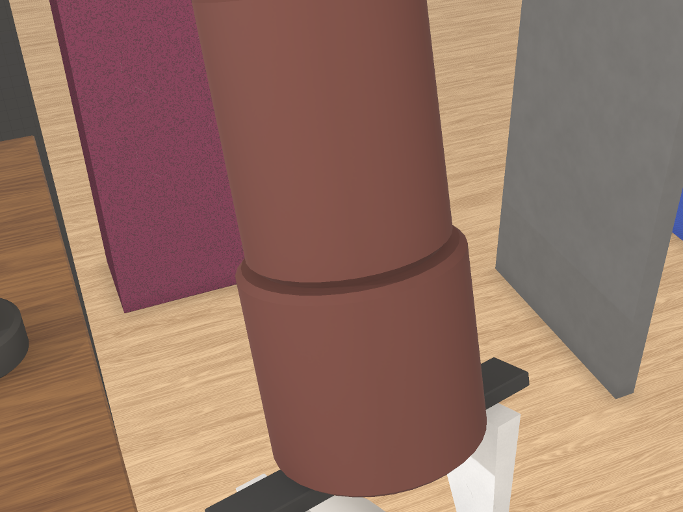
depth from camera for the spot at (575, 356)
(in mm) Approximately 1877 millimeters.
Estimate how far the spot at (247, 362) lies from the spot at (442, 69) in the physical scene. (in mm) It comes to 1552 millimeters.
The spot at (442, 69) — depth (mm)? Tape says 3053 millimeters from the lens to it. The stated value is 3053 millimeters.
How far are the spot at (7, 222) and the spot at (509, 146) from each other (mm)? It comes to 1270 millimeters.
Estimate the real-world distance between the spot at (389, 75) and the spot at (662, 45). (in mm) Straight line: 1311 millimeters.
